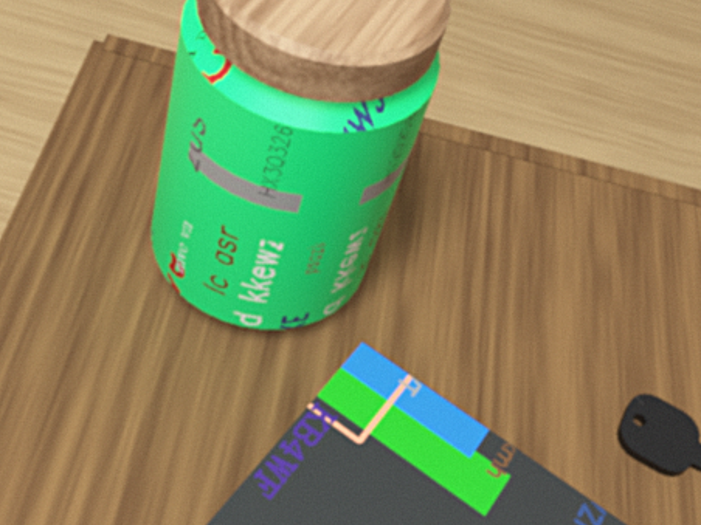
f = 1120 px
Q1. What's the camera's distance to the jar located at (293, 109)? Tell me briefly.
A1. The range from the camera to the jar located at (293, 109) is 0.25 metres.

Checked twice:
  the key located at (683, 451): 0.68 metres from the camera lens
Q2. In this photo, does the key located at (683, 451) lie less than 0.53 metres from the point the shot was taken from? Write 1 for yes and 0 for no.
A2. 0

